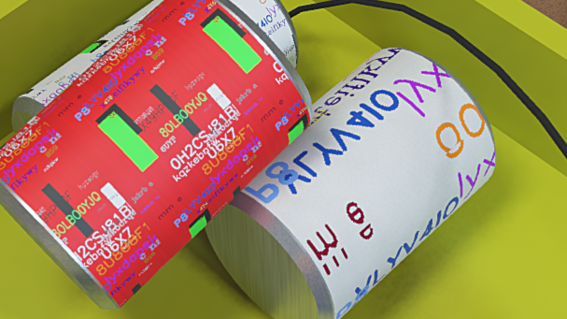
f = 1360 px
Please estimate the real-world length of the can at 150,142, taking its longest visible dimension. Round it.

11 cm

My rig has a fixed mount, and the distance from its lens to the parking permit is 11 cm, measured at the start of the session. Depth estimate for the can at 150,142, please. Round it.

48 cm

